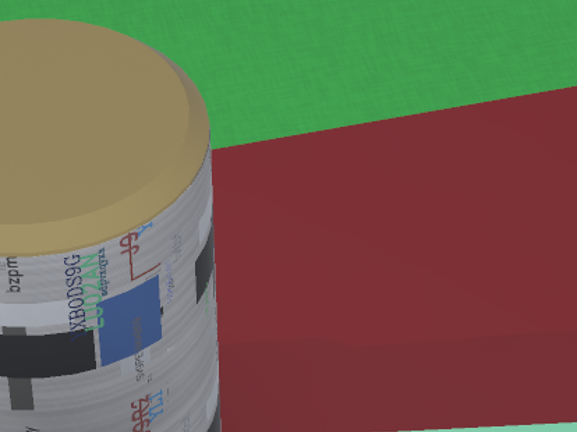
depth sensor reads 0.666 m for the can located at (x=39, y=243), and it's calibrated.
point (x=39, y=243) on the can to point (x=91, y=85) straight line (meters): 0.061
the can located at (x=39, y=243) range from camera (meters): 0.666
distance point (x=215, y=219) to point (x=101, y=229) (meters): 0.216
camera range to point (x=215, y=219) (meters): 0.884
